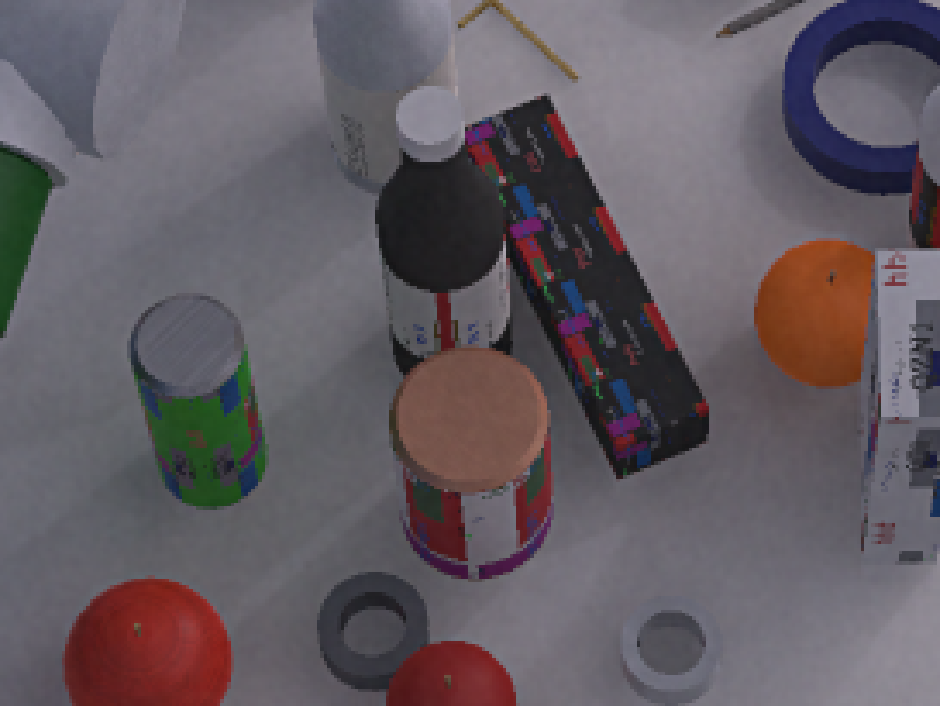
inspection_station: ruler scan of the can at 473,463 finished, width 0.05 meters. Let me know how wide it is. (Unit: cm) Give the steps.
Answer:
Real size: about 5.0 cm (your figure)
There's nothing to calculate: the width is 5.0 cm.
